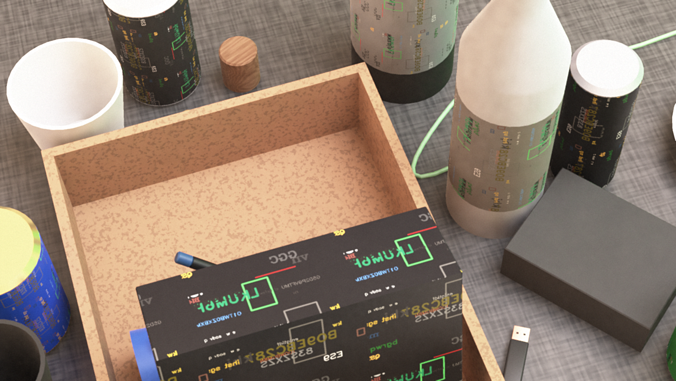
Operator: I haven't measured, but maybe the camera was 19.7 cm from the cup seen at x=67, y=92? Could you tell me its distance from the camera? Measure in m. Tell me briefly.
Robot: Close to 1.024 m.
